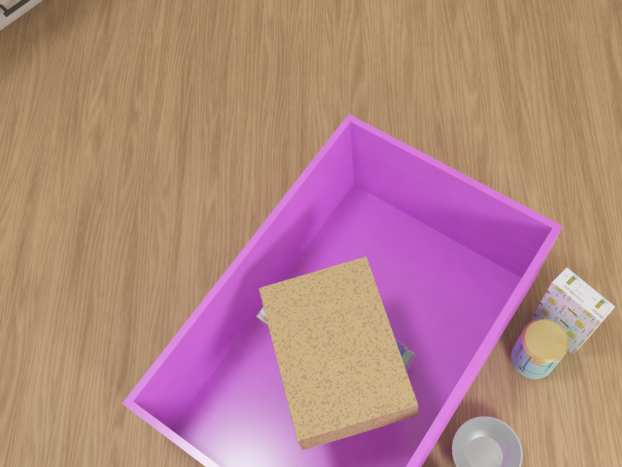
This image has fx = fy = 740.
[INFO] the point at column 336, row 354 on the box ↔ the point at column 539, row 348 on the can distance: 13.3 inches
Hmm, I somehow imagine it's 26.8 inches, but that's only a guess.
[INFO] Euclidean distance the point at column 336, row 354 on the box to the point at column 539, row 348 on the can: 13.3 inches
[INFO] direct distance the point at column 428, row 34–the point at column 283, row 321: 31.6 inches
